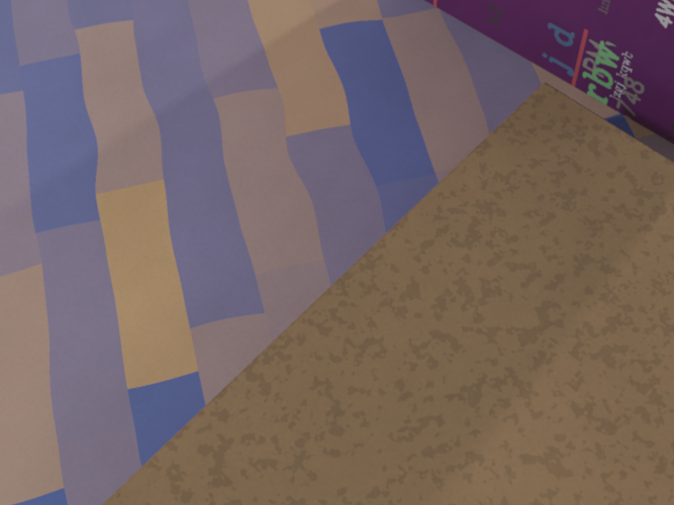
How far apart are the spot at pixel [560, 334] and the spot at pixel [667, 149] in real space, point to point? 0.071 m.
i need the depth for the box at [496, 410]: 0.191 m.
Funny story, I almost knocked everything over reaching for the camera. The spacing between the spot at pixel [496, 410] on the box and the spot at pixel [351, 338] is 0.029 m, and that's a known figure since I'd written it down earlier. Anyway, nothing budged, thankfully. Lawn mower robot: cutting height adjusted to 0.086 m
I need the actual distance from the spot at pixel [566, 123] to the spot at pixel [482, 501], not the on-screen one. 0.082 m.
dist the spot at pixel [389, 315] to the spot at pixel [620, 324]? 0.042 m.
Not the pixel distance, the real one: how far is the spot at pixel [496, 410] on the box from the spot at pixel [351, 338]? 0.029 m.
